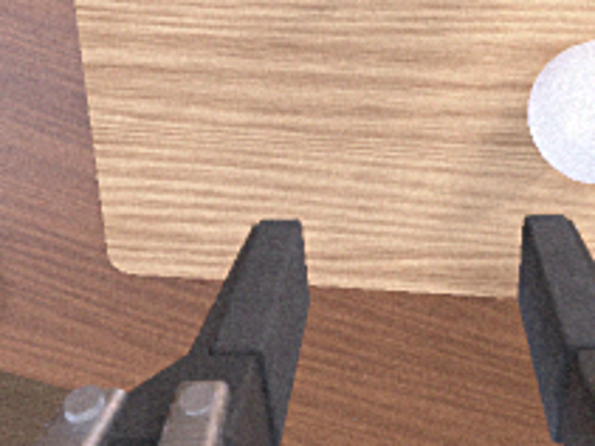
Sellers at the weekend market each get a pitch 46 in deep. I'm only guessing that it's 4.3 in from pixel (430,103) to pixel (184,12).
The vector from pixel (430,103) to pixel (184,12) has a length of 5.1 in.
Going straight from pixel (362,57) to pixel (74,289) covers 9 in.
